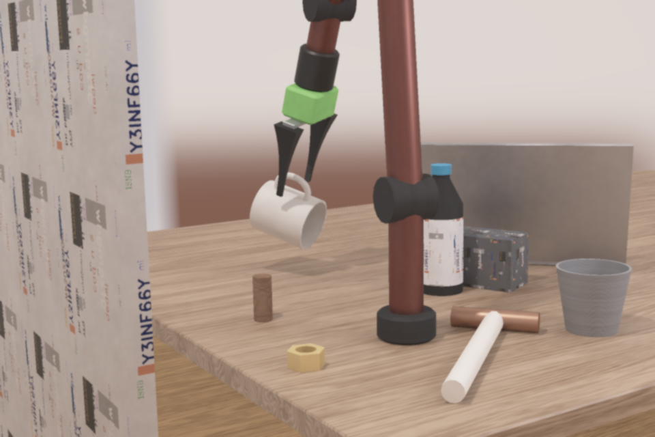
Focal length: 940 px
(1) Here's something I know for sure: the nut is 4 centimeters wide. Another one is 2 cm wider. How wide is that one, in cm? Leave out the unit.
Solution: 6
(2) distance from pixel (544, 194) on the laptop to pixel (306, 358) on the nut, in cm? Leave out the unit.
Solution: 57.1
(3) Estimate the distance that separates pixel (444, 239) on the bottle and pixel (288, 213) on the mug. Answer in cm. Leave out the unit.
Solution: 24.4
